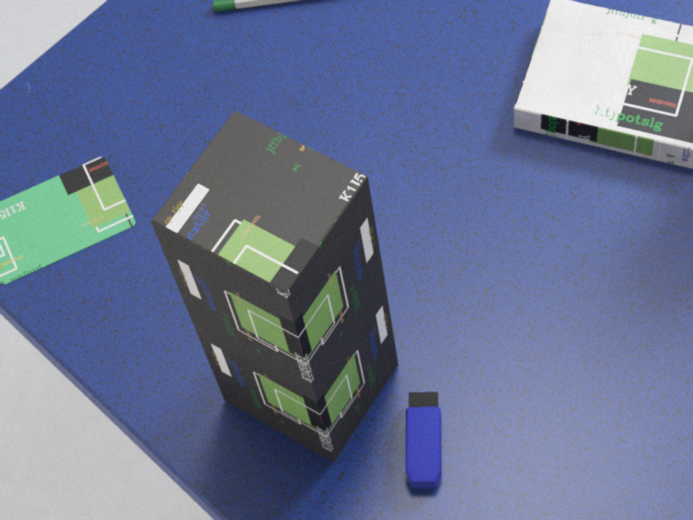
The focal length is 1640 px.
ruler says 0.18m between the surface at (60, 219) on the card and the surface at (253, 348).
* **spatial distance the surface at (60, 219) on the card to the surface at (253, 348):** 0.18m
